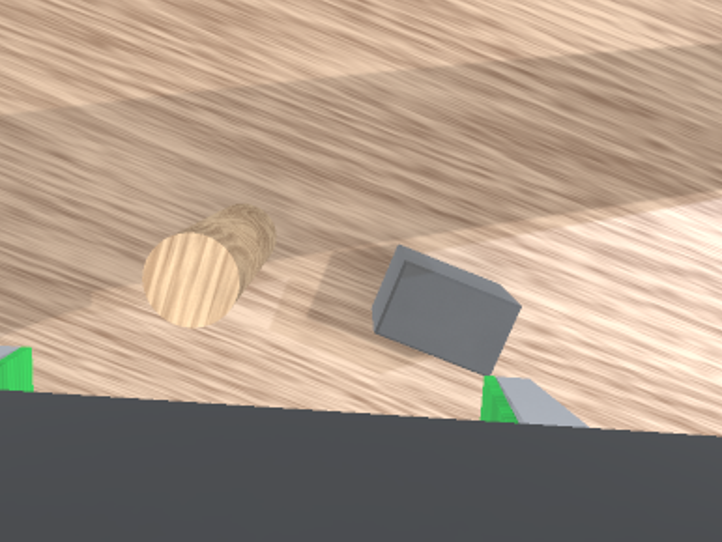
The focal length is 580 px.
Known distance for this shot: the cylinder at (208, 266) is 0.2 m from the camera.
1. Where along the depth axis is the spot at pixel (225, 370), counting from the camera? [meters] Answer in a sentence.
That's 0.309 m.
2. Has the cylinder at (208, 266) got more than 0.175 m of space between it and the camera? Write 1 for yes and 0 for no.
1
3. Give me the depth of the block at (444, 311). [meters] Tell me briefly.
Depth: 0.258 m.
